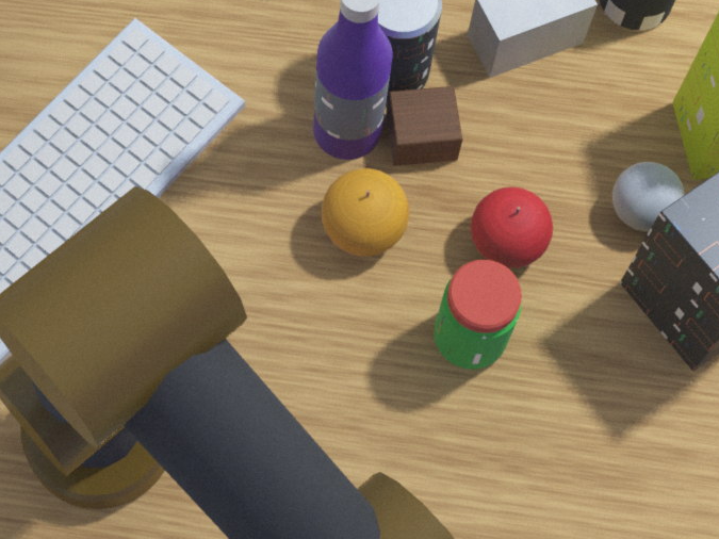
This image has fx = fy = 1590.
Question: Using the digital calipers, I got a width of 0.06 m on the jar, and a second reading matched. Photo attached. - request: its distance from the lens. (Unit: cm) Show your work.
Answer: Real size: about 6.0 cm (from the question)
Edge pixels: (441, 302), (514, 326)
Size in pixels = sqrt((514 - 441)^2 + (326 - 302)^2) = 77 px
Distance = focal length * real size / size in pixels = 1590 * 6.0 / 77 = 123.9 cm
